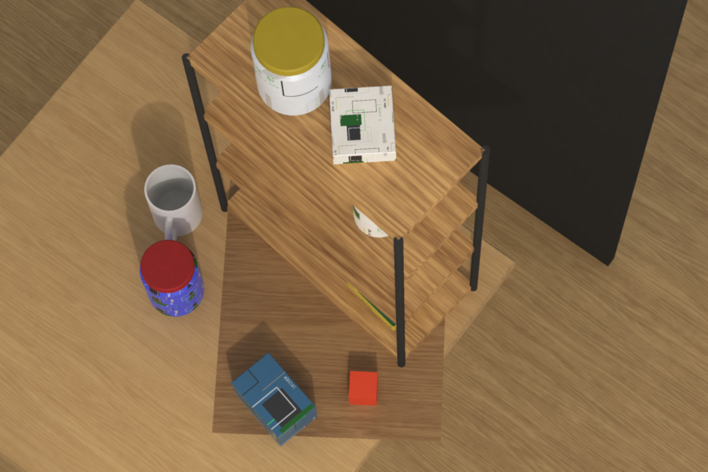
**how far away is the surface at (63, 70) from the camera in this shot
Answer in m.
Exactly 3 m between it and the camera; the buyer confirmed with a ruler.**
3 m

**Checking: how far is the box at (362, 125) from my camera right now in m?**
1.82 m

